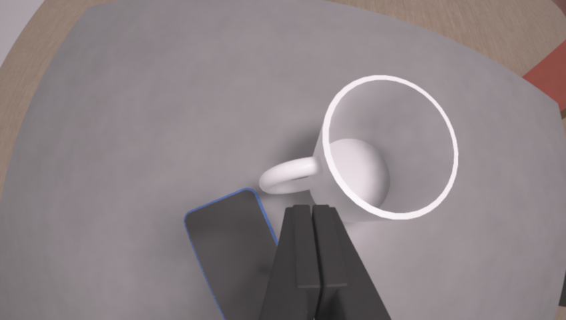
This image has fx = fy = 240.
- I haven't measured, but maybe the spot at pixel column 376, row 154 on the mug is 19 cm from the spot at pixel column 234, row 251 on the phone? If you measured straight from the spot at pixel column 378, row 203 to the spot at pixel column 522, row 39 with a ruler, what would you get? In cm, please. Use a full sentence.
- A string stretched from the spot at pixel column 378, row 203 to the spot at pixel column 522, row 39 would measure 272 cm.
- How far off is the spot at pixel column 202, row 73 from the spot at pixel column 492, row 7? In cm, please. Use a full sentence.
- The segment joining the spot at pixel column 492, row 7 and the spot at pixel column 202, row 73 has a length of 278.5 cm.
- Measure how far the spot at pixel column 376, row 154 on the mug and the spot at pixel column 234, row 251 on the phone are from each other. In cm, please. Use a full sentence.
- Going straight from the spot at pixel column 376, row 154 on the mug to the spot at pixel column 234, row 251 on the phone covers 15.2 cm.
